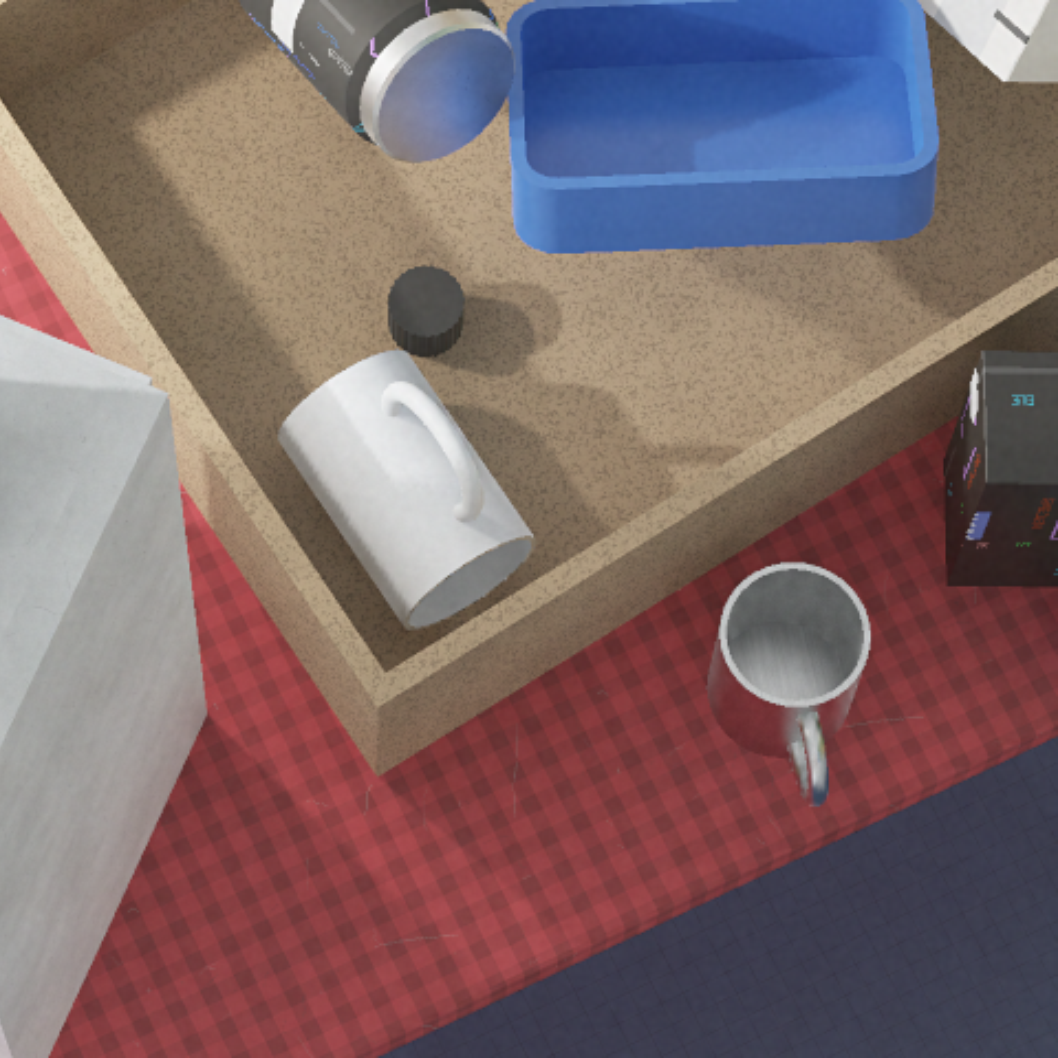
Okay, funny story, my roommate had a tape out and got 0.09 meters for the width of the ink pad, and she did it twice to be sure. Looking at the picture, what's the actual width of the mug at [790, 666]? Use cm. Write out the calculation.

Distance from the camera ≈ 217.1 cm
Edges: (712, 657), (852, 697)
Size in pixels = √((852 − 712)² + (697 − 657)²) = 146 px
Focal length ≈ 4710 px
True size = distance from the camera × size in pixels / focal length = 217.1 × 146 / 4710 = 6.7 cm
